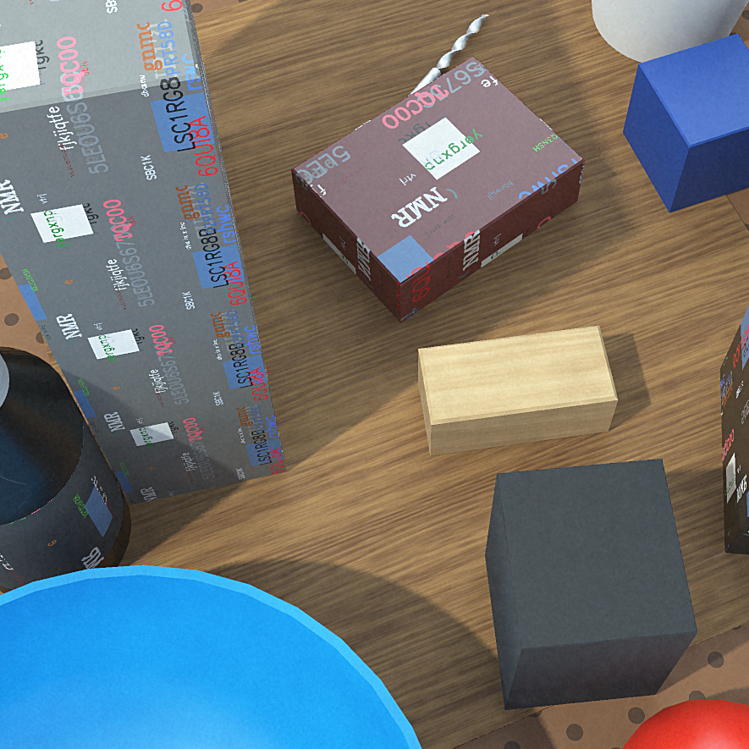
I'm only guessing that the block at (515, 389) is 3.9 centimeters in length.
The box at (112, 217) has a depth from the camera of 31 centimeters.
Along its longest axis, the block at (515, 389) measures 6.8 centimeters.
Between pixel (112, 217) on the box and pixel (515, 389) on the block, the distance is 18 centimeters.
